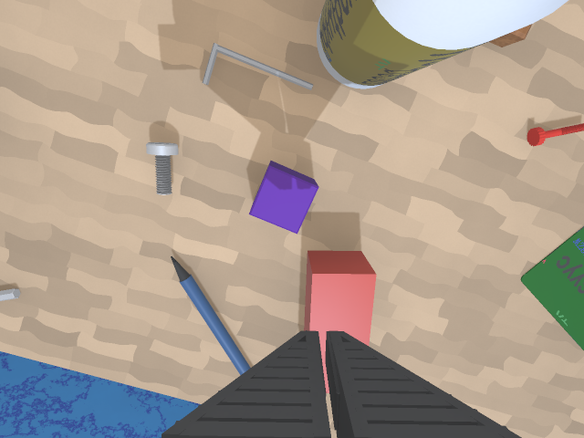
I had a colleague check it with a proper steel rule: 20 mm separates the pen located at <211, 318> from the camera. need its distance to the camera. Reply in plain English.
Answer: Roughly 19.7 cm. The 20 mm figure must have the wrong number or unit.
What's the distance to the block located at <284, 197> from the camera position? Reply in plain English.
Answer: The depth is 15.9 cm.
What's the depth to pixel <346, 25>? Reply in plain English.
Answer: About 10.5 cm.
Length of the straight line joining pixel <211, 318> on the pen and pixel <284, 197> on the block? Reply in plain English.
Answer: Roughly 9.1 cm.
